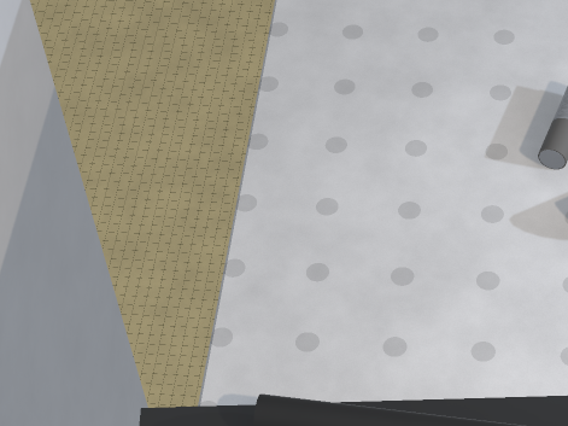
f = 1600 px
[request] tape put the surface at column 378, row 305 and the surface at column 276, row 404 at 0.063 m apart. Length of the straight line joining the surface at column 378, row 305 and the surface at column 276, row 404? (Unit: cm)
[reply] 6.3 cm
